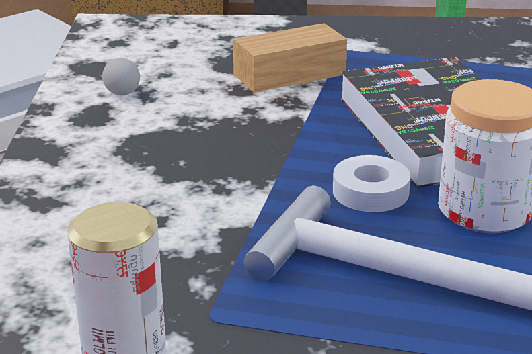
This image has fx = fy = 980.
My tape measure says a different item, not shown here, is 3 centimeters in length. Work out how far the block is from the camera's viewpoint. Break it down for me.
True size ≈ 12.8 cm
Edge pixels: (233, 67), (346, 48)
Size in pixels = √((346 - 233)² + (67 - 48)²) = 115 px
Distance = focal length · true size / size in pixels = 980 · 12.8 / 115 = 109.1 cm
